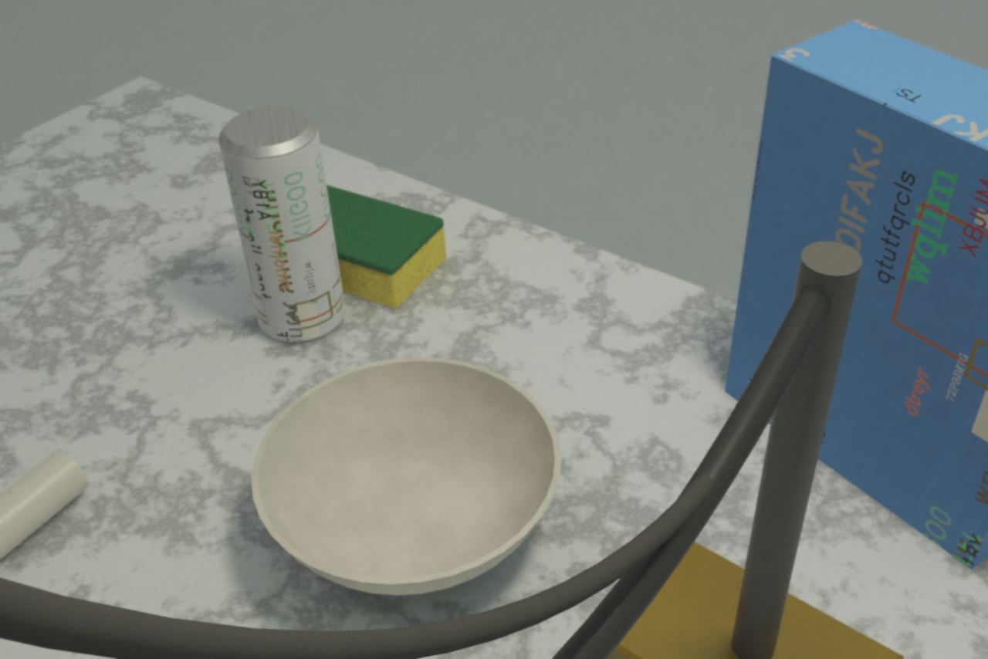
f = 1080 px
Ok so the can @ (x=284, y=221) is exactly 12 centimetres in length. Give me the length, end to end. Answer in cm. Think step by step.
Real size = 12.0 cm (as stated)
There's nothing to calculate: the length is 12.0 cm.
